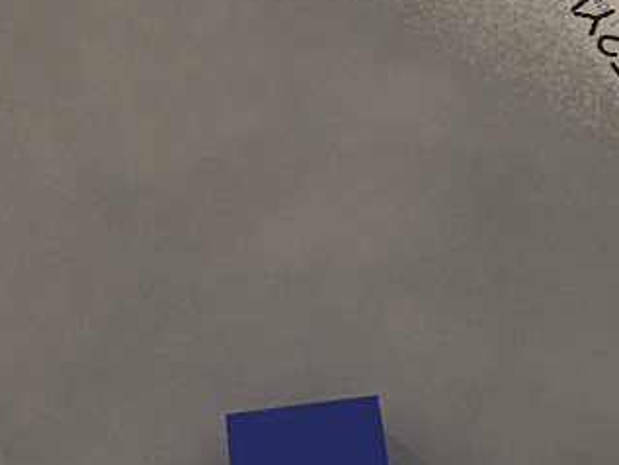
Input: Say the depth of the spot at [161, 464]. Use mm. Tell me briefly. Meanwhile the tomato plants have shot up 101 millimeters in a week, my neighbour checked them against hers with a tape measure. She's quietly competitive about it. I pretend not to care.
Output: It's 213 millimeters away.
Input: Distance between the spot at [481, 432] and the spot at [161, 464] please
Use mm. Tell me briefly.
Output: Approximately 93 millimeters.
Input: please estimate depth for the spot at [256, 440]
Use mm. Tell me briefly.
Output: Maybe 185 millimeters.
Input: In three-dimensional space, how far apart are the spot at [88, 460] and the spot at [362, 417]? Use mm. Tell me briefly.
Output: About 82 millimeters apart.
